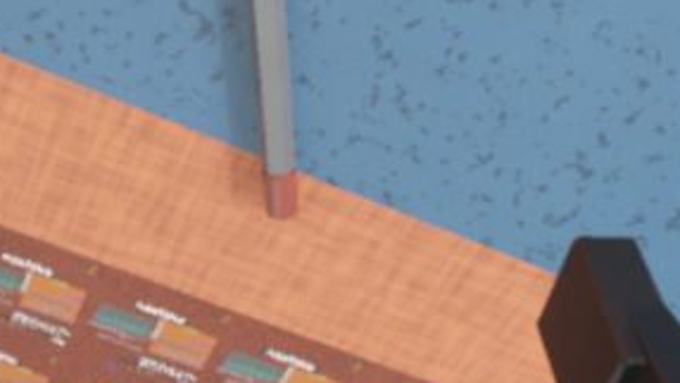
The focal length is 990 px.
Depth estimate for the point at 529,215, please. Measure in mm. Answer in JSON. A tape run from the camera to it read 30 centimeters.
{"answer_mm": 300}
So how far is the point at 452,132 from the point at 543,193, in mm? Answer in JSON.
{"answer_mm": 34}
